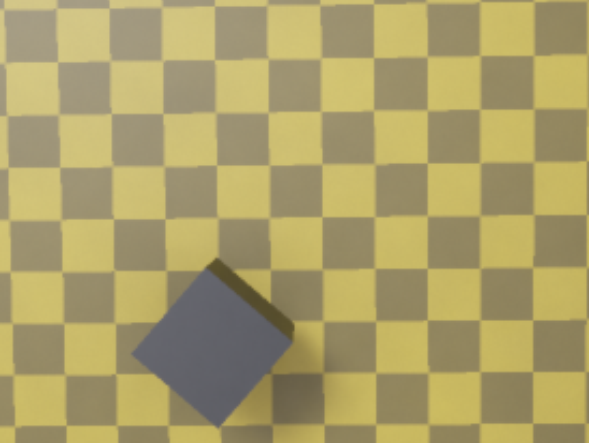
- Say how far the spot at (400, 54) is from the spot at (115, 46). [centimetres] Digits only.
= 8.8
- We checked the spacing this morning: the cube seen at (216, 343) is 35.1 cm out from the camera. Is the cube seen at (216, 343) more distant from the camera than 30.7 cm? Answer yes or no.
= yes
